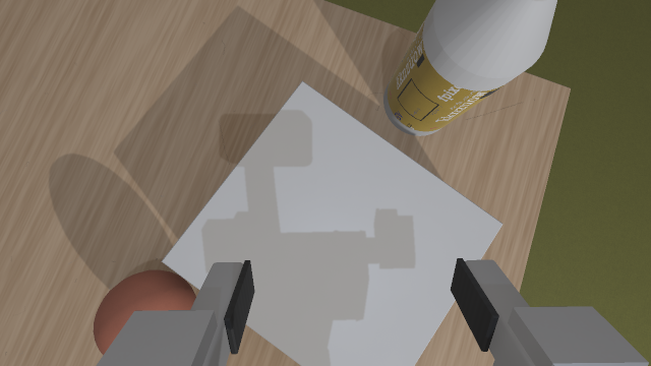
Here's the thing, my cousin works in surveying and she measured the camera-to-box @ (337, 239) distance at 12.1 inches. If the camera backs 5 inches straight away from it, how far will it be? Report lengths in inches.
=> 17.1 inches
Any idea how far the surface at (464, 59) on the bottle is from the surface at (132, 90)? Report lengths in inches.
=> 15.1 inches
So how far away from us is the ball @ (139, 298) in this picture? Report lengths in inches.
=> 11 inches
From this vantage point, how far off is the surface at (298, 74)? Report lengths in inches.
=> 15.6 inches
